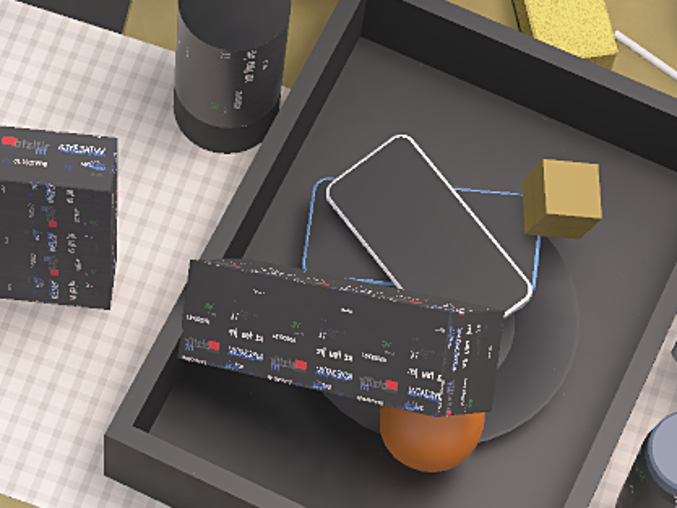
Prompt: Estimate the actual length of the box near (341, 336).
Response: ~0.21 m.

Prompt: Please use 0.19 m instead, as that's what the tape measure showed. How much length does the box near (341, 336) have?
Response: 0.19 m.

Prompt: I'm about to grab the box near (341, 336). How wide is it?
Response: ~0.07 m.

